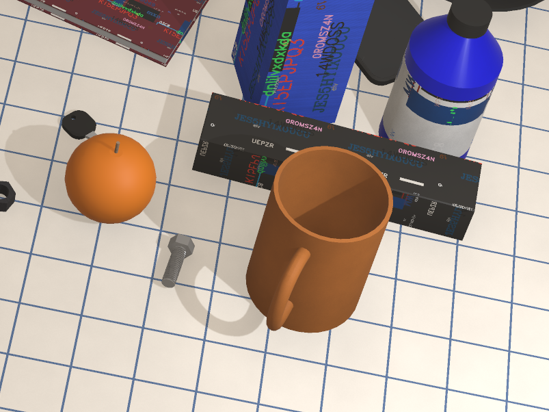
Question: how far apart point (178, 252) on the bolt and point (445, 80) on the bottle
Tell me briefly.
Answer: Roughly 23 cm in a straight line.

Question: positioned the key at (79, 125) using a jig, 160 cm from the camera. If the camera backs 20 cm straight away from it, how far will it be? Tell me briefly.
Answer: That comes to 180 cm.

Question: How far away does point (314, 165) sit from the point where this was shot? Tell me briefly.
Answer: That's 151 cm.

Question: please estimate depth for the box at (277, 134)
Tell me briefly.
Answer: That's 159 cm.

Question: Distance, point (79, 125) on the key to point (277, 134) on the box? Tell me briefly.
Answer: I get 14 cm.

